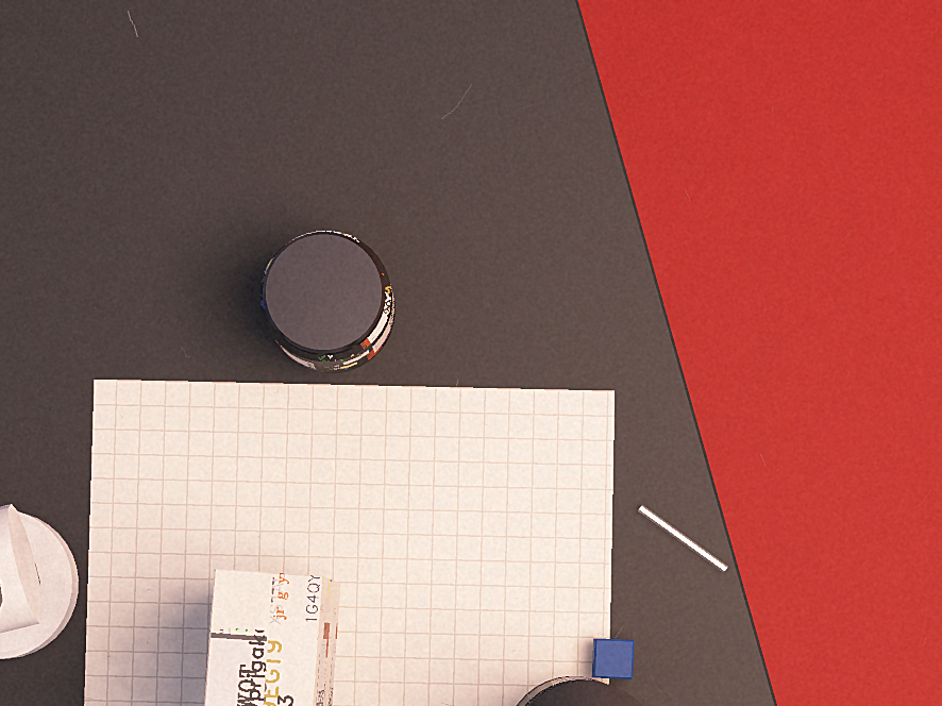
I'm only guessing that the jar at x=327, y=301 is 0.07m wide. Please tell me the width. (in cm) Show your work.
Distance ~ 167.6 cm
Edges: (266, 326), (388, 278)
Size in pixels = sqrt((388 - 266)**2 + (326 - 278)**2) = 131 px
Focal length ~ 2750 px
True size = distance * size in pixels / focal length = 167.6 * 131 / 2750 = 8.0 cm
